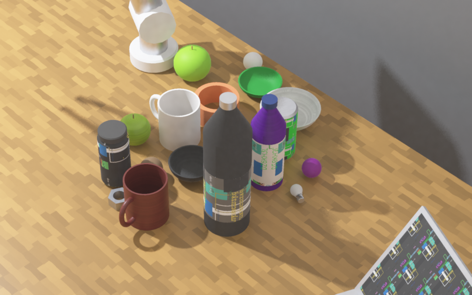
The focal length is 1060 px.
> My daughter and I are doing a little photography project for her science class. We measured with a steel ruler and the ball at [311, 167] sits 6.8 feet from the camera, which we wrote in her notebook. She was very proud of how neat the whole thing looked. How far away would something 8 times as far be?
That comes to 54.4 feet.
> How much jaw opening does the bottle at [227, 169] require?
For the bottle at [227, 169], the width is 0.3 feet.
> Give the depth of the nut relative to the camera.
Relative to the camera, the nut sits at a depth of 6.7 feet.
